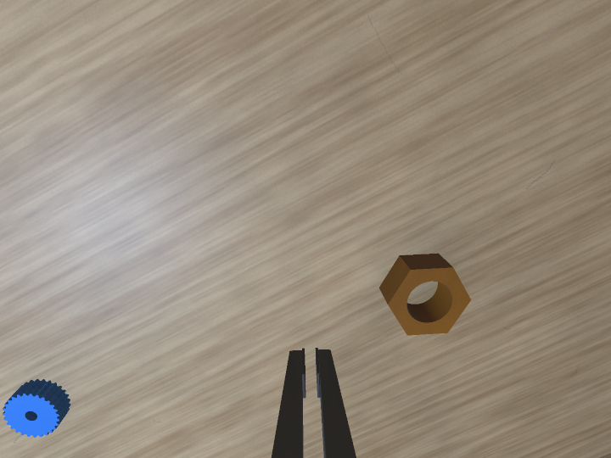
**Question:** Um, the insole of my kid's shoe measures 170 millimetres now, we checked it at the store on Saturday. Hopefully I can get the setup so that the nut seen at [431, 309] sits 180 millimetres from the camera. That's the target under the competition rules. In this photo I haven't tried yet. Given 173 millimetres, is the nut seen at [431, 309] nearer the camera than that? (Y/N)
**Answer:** N

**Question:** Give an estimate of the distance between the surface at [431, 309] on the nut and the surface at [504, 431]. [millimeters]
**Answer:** 117 millimetres

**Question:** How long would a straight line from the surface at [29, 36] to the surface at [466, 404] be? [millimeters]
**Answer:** 313 millimetres

